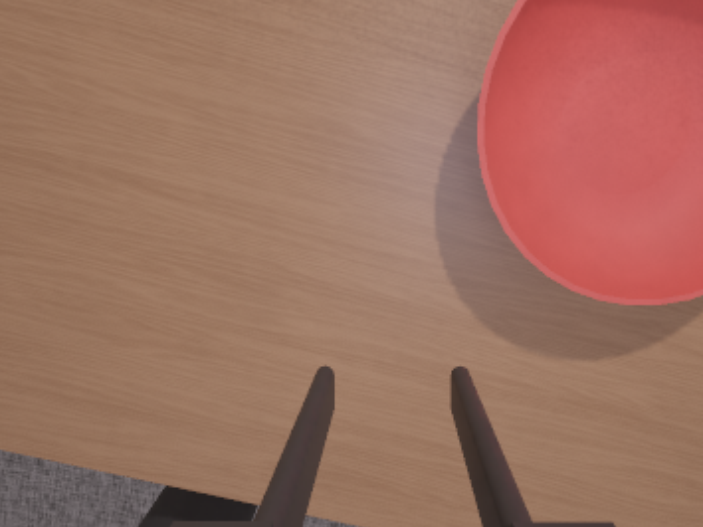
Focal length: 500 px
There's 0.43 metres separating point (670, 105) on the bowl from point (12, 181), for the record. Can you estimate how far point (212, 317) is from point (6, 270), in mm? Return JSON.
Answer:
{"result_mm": 143}
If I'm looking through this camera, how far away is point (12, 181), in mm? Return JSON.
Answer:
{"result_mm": 354}
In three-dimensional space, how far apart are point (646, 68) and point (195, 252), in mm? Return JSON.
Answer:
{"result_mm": 316}
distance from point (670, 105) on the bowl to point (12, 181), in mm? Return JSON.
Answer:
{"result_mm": 430}
